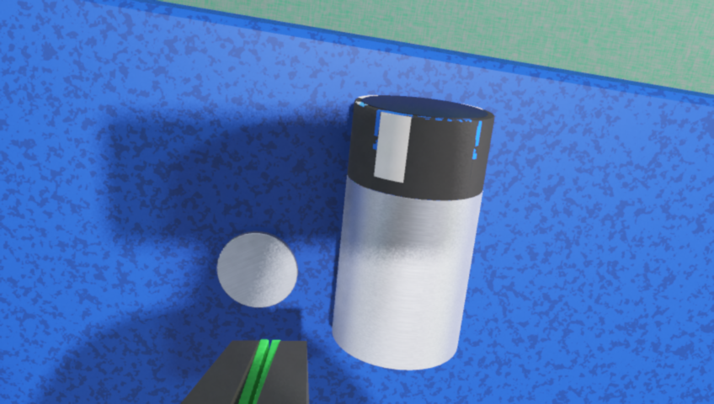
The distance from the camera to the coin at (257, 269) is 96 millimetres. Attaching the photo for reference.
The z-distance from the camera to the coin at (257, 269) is 96 millimetres.
